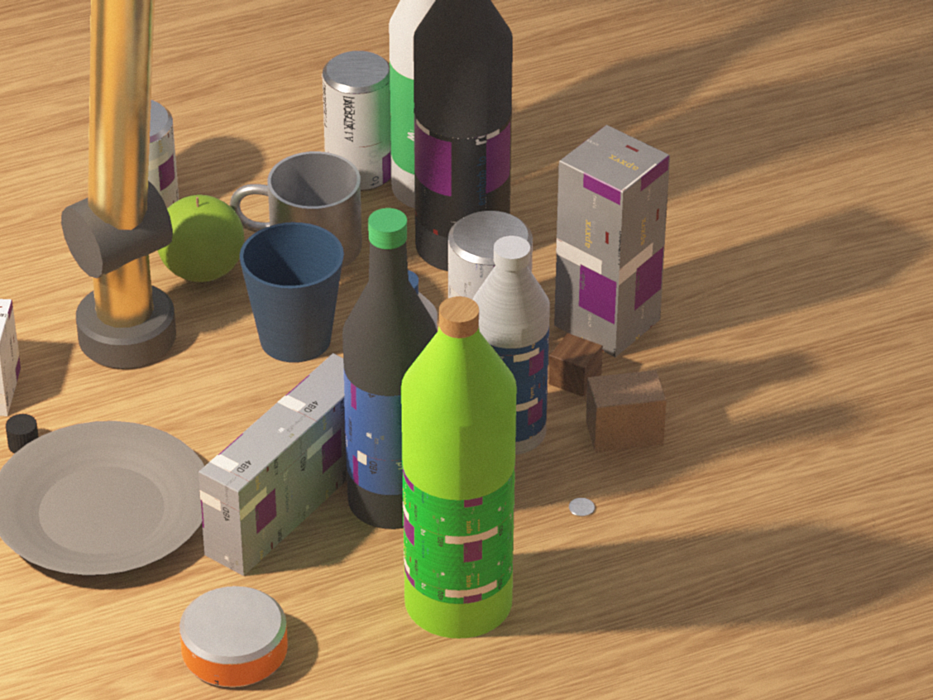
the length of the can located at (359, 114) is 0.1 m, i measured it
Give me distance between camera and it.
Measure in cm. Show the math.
Physical size ≈ 10.0 cm (as stated)
Endpoints: (355, 50), (357, 169)
Size in the image = √((357 - 355)² + (169 - 50)²) = 119 px
Focal length ≈ 3010 px
Distance from the camera = focal length · physical size / size in the image = 3010 · 10.0 / 119 = 252.9 cm
